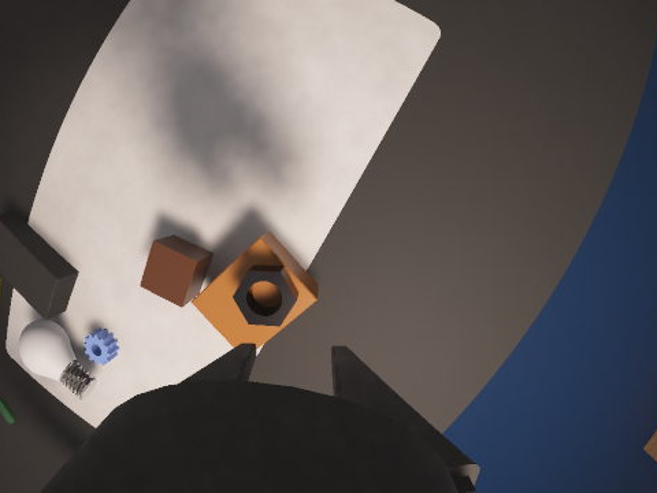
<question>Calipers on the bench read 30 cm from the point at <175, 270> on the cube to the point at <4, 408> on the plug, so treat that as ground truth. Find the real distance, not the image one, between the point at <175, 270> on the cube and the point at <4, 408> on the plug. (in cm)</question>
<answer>30 cm</answer>
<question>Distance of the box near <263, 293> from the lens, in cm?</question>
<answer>approximately 17.4 cm</answer>
